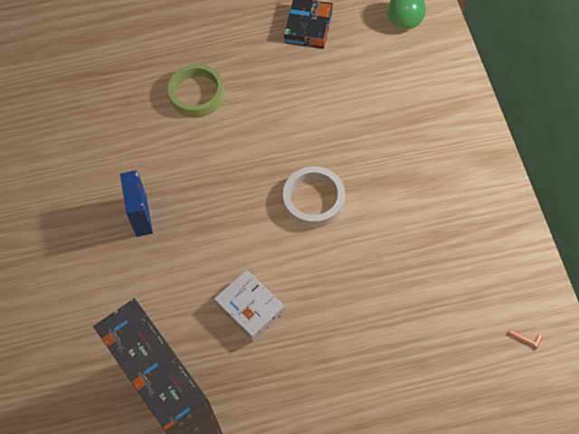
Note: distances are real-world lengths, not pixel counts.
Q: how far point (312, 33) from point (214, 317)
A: 0.53 m
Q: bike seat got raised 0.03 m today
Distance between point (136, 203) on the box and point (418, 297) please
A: 0.45 m
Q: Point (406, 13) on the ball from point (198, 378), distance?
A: 0.7 m
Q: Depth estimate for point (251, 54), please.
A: 1.55 m
